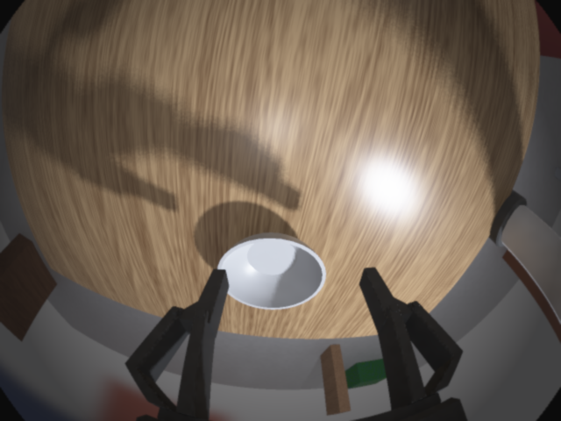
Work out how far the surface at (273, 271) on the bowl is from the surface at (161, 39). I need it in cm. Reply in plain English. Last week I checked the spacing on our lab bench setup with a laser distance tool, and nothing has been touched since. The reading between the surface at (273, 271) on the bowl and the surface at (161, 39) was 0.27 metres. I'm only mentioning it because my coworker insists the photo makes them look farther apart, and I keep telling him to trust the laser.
Based on your figure, 27 centimeters.
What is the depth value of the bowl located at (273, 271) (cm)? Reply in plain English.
23.7 centimeters.
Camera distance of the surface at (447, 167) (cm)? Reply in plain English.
The camera is 17.3 centimeters from the surface at (447, 167).
